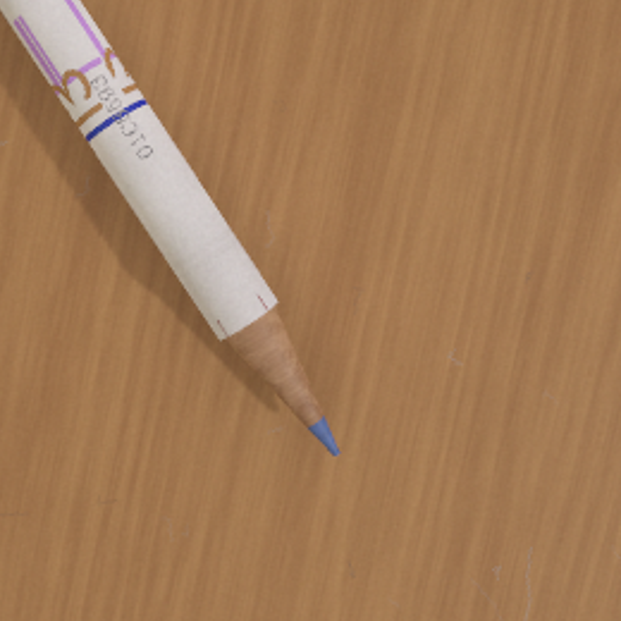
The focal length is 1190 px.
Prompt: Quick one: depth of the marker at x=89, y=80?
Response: About 19.5 centimetres

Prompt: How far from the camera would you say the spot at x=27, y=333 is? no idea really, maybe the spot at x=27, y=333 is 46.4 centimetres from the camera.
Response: About 21.2 centimetres

